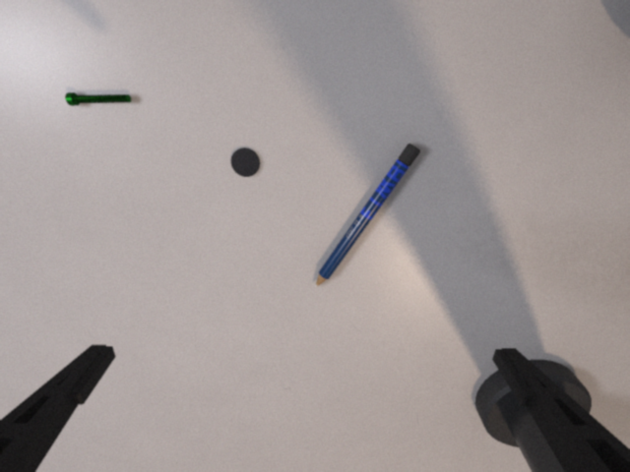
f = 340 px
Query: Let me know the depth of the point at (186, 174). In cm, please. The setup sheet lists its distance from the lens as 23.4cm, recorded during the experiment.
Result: 23.4cm
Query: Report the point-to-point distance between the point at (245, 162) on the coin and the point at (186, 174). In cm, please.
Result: about 4.3cm
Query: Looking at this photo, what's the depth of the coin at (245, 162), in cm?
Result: about 22.7cm
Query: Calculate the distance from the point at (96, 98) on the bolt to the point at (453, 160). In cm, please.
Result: about 22.9cm
